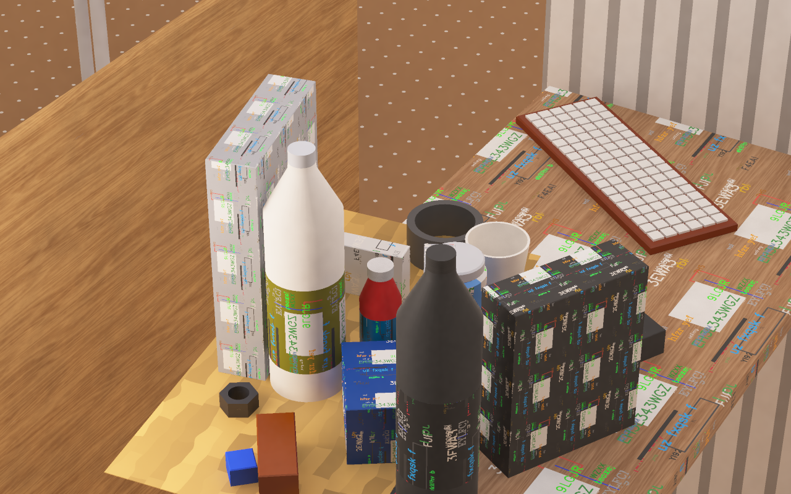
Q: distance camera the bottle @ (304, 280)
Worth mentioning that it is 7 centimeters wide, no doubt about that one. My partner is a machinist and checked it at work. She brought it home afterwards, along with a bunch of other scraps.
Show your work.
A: True size = 7.0 cm (given)
Opposite edges: (265, 273), (344, 269)
Size in pixels = sqrt((344 - 265)^2 + (273 - 269)^2) = 79 px
Focal length: about 1950 px
Depth = focal length * true size / size in pixels = 1950 * 7.0 / 79 = 172.8 cm
